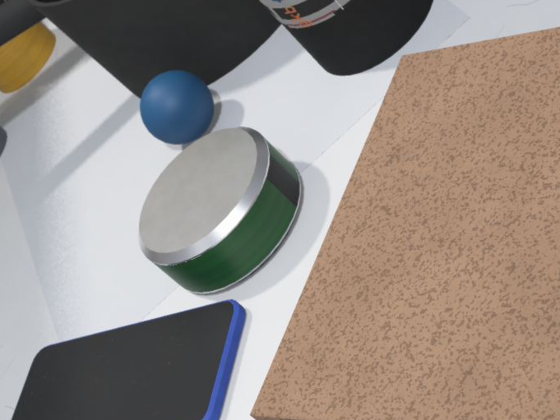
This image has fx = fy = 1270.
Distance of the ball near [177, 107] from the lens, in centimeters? About 71cm.
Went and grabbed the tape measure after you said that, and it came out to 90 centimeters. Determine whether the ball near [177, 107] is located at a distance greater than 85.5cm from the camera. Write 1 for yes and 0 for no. 1
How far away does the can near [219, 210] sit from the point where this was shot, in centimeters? 78.1cm.
